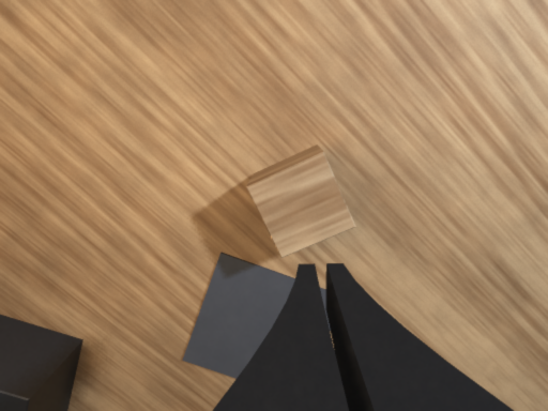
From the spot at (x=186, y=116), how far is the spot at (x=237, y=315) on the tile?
Approximately 156 millimeters.
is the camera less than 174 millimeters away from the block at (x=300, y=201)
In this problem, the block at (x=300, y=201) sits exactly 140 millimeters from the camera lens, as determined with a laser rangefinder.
Yep
